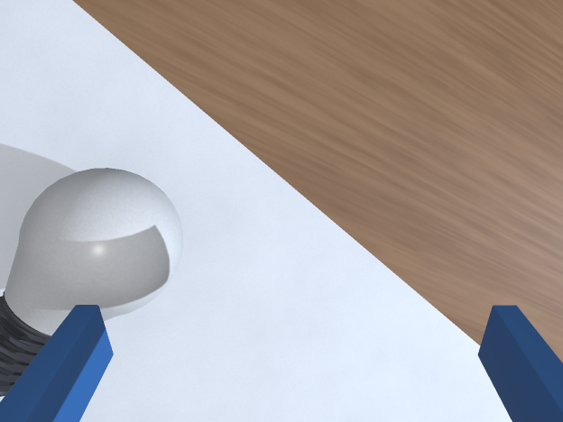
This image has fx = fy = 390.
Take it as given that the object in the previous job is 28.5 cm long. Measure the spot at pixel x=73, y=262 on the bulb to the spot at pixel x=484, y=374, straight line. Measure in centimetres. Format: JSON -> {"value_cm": 21}
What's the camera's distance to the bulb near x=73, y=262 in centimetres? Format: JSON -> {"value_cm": 11.3}
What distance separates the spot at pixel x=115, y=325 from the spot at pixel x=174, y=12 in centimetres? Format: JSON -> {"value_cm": 13.1}
